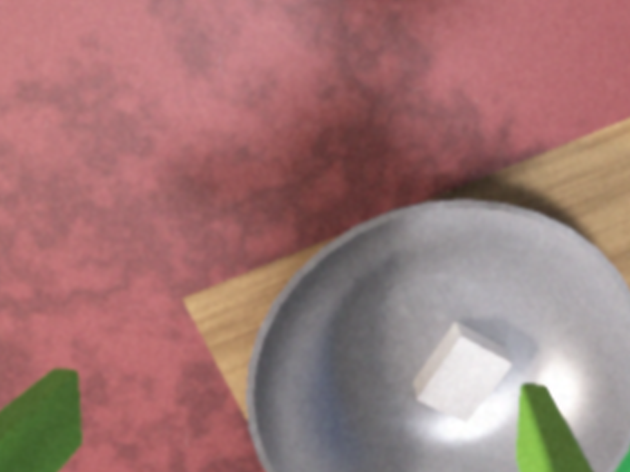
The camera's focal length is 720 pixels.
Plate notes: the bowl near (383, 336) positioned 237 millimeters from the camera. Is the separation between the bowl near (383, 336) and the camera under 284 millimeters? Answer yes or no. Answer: Yes.
